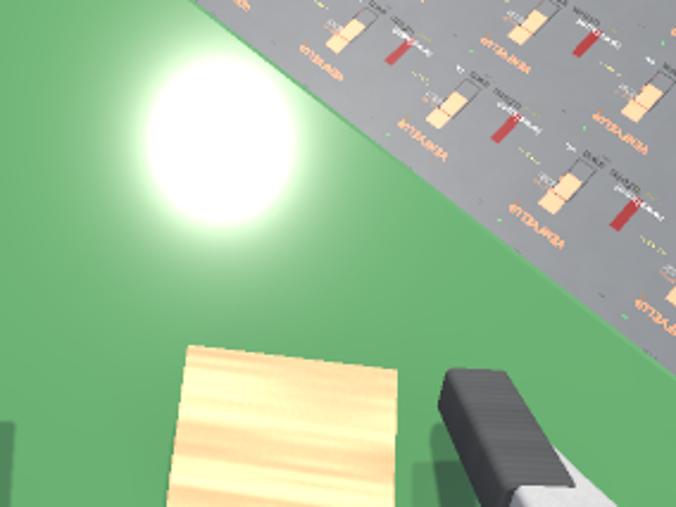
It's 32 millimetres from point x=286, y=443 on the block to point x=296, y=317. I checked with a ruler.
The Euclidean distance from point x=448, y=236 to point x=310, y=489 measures 66 millimetres.
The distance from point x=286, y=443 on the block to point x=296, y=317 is 32 millimetres.
